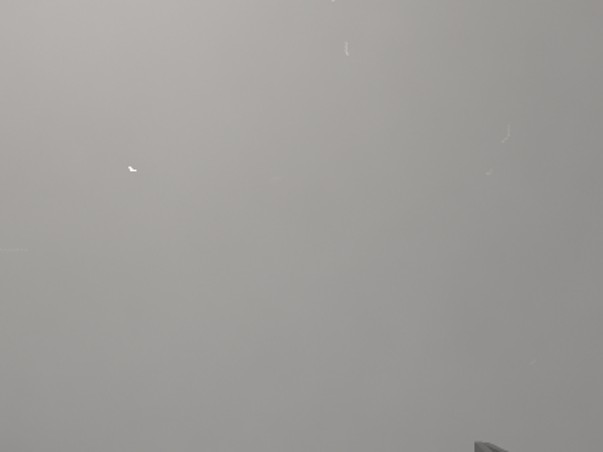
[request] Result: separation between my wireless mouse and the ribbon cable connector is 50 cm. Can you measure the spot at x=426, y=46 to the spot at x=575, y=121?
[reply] Estimated: 5.7 cm.
